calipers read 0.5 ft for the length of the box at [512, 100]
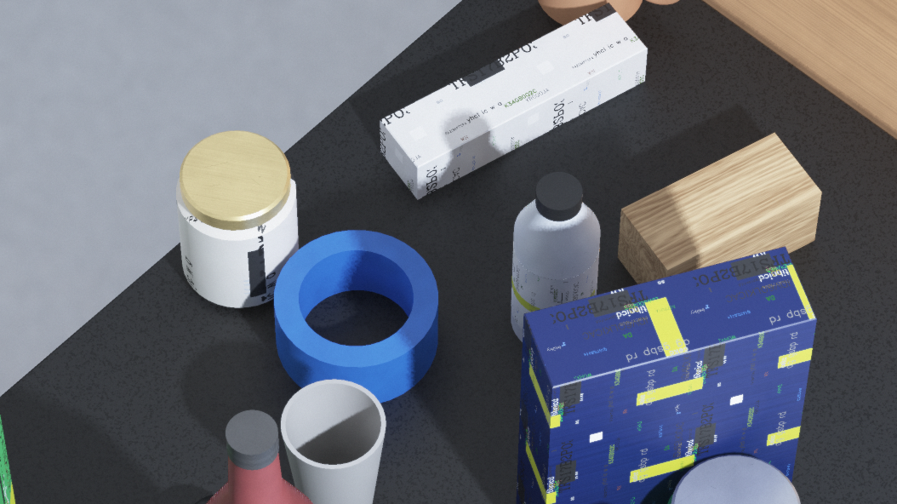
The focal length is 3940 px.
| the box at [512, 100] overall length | 0.5 ft |
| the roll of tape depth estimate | 6.8 ft |
